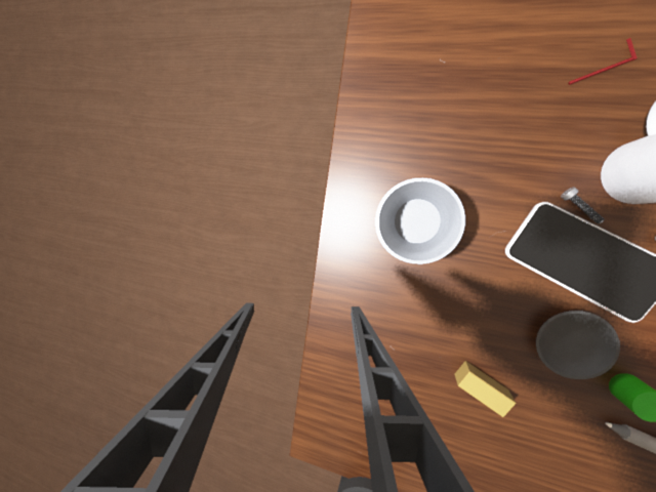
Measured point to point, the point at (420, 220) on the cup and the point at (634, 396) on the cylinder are 278 mm apart.
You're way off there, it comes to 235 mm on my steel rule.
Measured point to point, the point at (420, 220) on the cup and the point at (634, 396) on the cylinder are 235 mm apart.
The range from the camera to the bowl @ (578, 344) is 283 mm.
